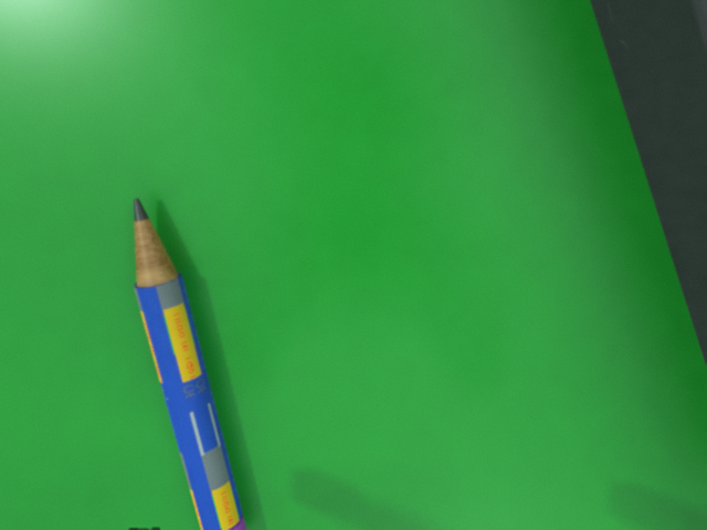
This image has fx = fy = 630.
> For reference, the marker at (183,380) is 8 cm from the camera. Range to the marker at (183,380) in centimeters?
It's 8cm away.
